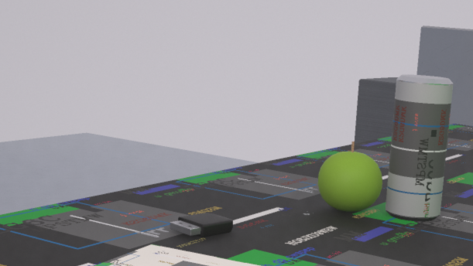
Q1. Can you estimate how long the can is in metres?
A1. 0.135 meters

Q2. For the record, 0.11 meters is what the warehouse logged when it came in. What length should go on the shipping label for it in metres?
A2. 0.11 meters

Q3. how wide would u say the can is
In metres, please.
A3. 0.042 meters

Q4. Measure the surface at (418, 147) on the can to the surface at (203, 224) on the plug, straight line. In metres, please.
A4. 0.176 meters

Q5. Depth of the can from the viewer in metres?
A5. 0.62 meters

